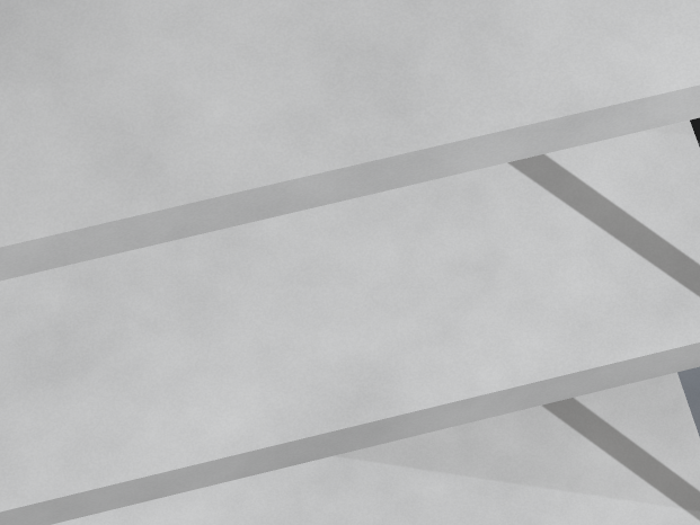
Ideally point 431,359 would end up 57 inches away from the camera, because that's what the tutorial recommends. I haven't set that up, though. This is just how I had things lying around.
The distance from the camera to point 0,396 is 39 inches.
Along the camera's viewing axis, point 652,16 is 34 inches out.
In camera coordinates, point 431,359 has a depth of 39 inches.
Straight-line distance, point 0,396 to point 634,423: 11 inches.
